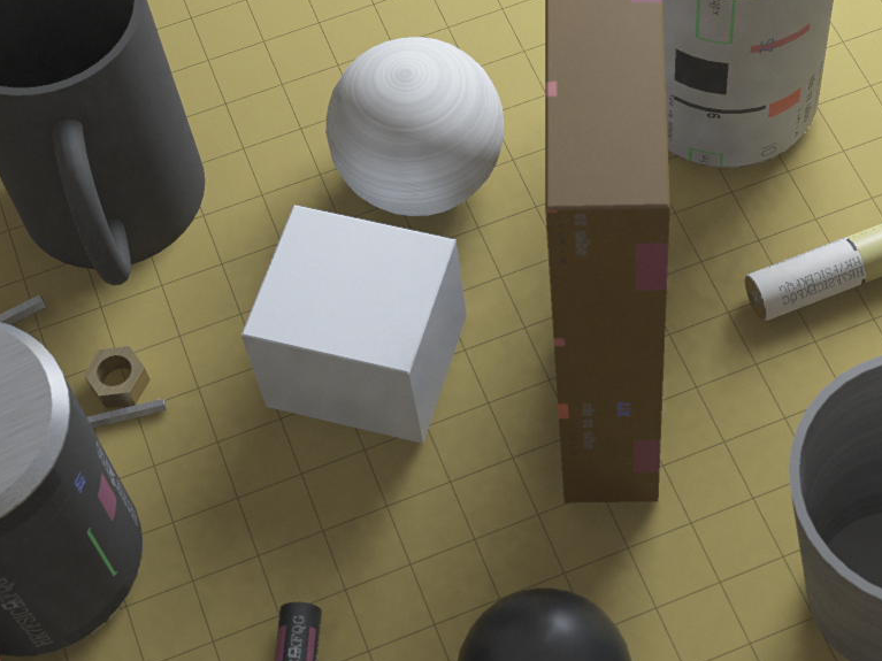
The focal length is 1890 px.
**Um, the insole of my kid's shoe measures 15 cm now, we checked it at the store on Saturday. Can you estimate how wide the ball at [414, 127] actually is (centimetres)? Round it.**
Around 6 cm.

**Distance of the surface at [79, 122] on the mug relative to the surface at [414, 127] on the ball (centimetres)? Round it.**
Around 12 cm.

